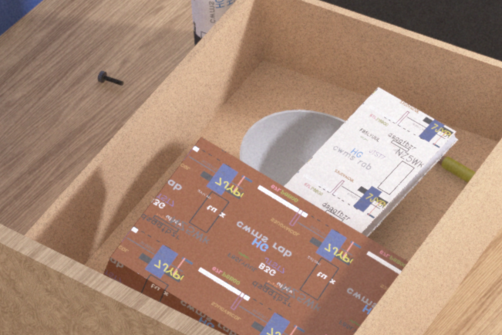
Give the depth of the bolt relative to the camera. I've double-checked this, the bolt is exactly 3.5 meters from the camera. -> 3.5 meters
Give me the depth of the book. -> 3.28 meters
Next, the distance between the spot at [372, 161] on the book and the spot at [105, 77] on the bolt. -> 0.41 meters
